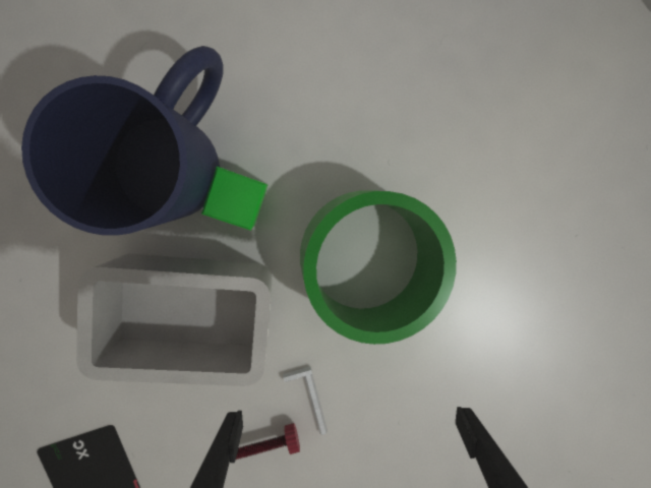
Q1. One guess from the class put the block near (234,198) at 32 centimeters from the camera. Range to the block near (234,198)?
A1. Around 23.2 centimeters.

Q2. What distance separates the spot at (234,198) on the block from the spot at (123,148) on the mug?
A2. I'd say 8.3 centimeters.

